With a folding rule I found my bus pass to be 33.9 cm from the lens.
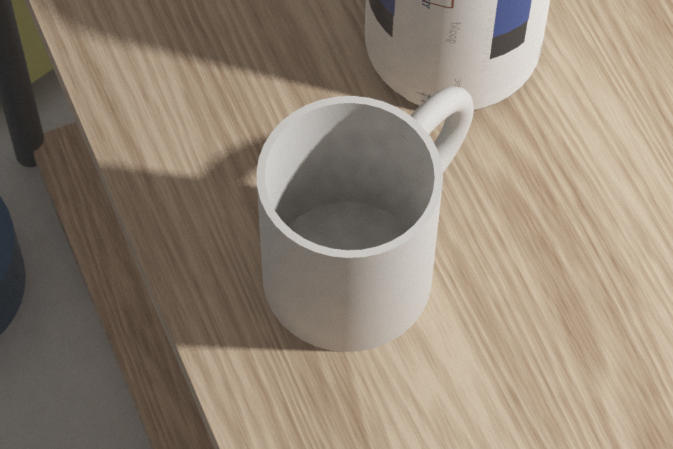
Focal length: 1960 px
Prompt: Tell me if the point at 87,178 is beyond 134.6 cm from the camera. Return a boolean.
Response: False

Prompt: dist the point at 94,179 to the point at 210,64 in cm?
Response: Around 34.8 cm.

